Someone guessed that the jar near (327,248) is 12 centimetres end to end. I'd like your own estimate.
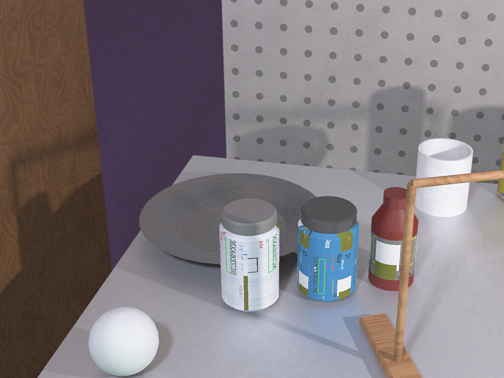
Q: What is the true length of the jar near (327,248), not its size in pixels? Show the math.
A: Depth ≈ 95.7 cm
Edge pixels: (327, 301), (328, 196)
Size in pixels = √((328 − 327)² + (301 − 196)²) = 105 px
Focal length ≈ 860 px
Actual size = depth × size in pixels ÷ focal length = 95.7 × 105 ÷ 860 = 11.7 cm
